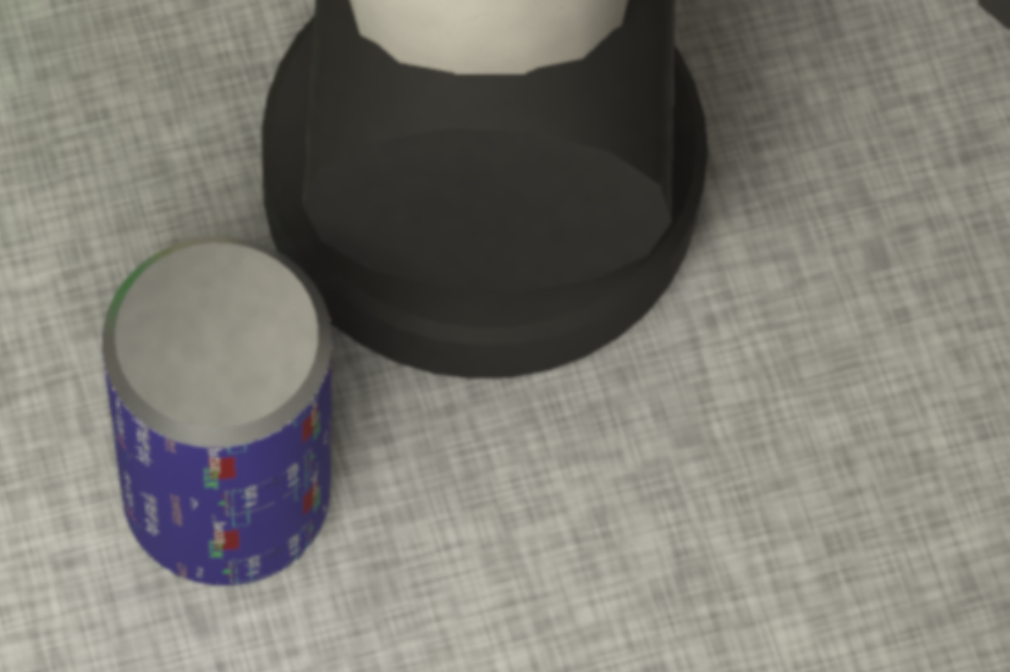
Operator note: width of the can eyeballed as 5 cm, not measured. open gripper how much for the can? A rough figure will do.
About 6 cm.
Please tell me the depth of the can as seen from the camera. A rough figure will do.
Maybe 104 cm.
